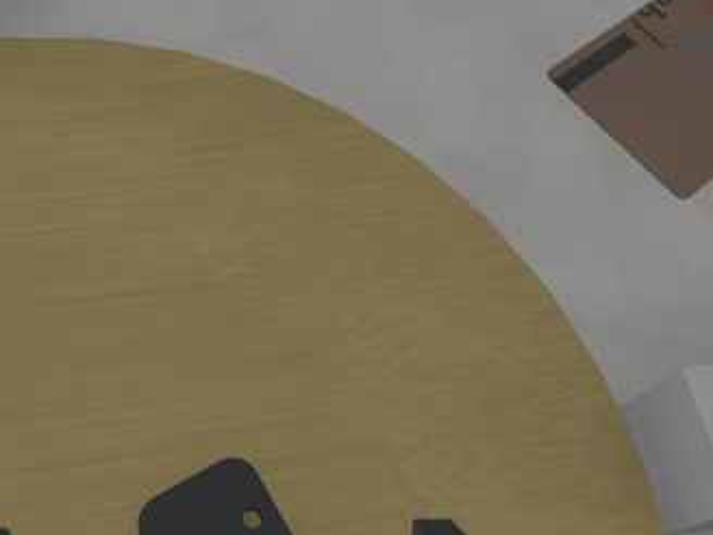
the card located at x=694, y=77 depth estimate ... 27.7 centimetres
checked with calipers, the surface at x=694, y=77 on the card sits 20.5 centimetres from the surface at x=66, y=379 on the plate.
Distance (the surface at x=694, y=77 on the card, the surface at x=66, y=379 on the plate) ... 20.5 centimetres
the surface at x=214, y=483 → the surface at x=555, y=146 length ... 13.6 centimetres
